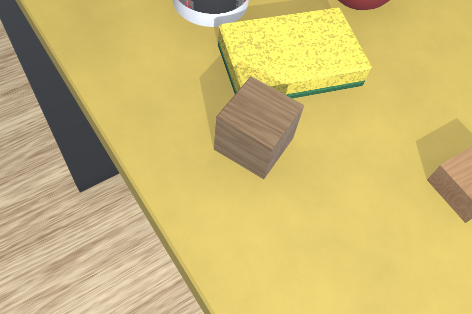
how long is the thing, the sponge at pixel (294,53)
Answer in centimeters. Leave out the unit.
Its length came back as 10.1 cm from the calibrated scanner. 10.1
